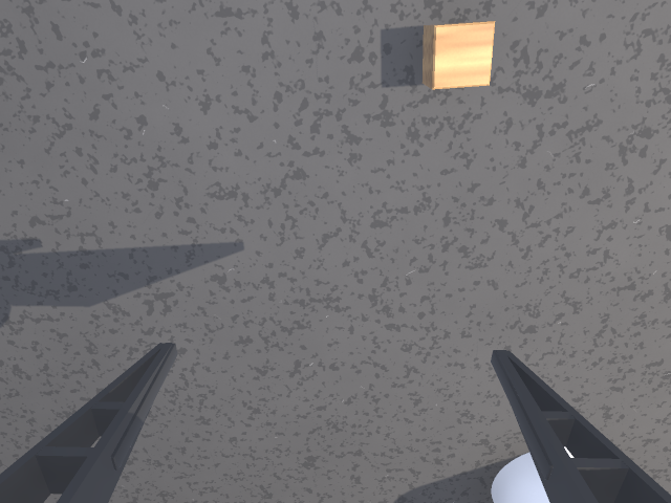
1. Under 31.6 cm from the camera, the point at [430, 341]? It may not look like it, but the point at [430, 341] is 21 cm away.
Yep.
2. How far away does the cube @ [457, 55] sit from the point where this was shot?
13.7 cm.
